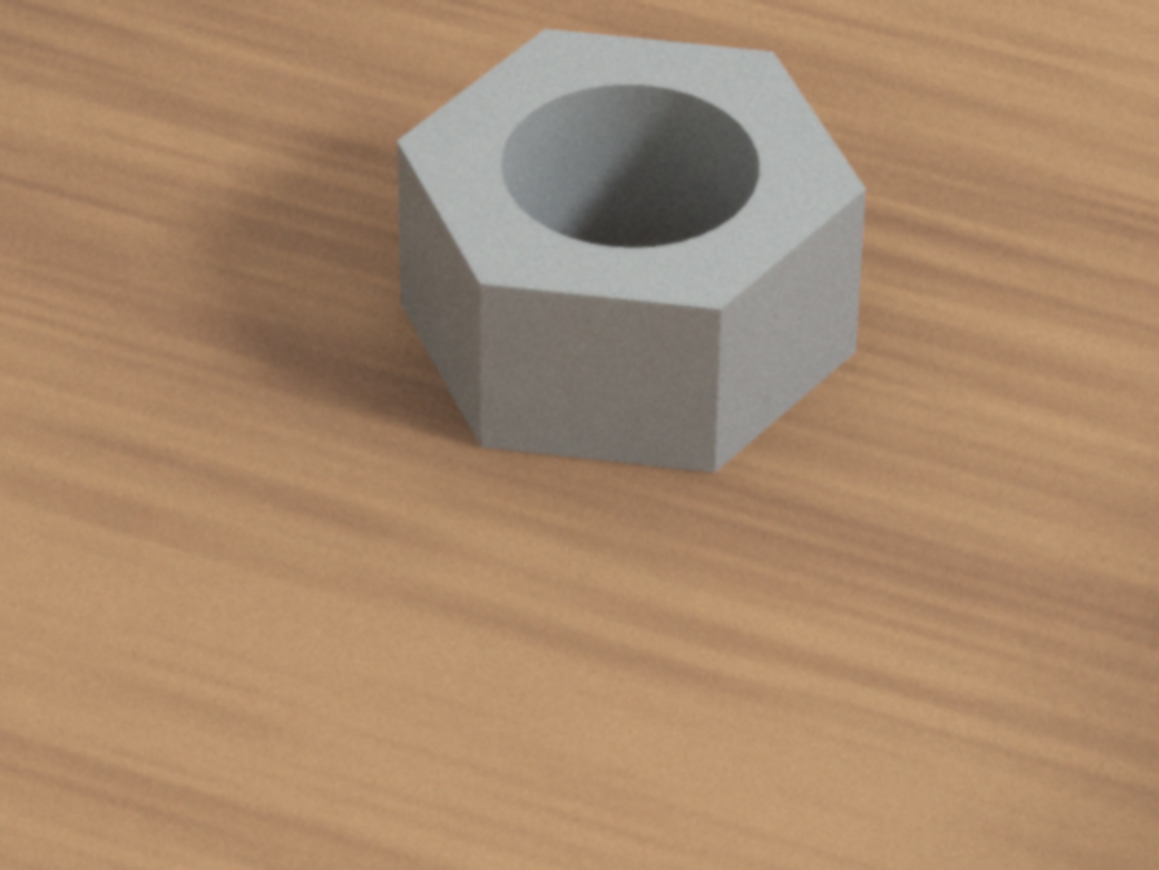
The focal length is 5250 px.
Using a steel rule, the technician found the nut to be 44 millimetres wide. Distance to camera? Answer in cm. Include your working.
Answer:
Actual size = 4.4 cm (your figure)
Edge pixels: (399, 227), (860, 273)
Size in pixels = √((860 - 399)² + (273 - 227)²) = 463 px
Distance from the camera = focal length · actual size / size in pixels = 5250 · 4.4 / 463 = 49.9 cm
